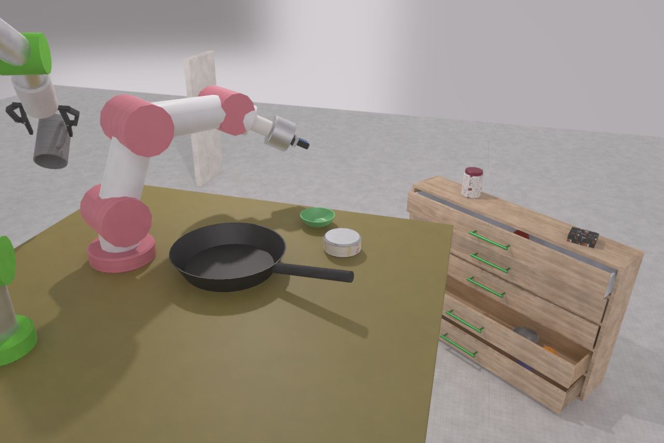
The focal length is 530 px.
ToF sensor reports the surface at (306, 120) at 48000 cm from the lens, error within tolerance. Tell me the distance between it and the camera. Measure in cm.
It looks closer to 529.2 cm, so I'd double-check that 48000 cm.
